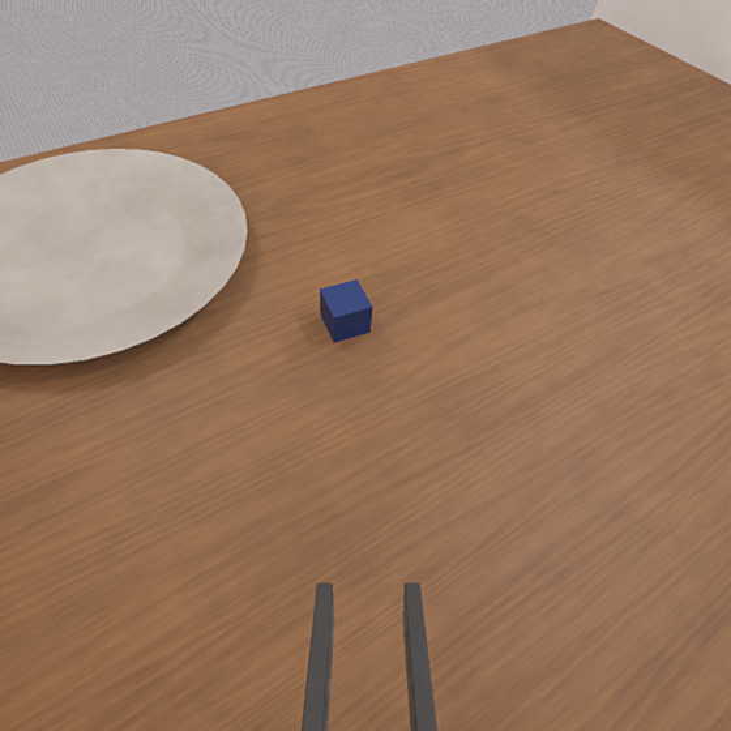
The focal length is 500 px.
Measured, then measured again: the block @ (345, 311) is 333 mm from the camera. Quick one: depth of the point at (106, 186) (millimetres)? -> About 428 mm.
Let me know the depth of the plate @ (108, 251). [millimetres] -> About 388 mm.
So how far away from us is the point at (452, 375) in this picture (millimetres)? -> About 342 mm.
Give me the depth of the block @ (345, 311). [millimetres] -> 333 mm.
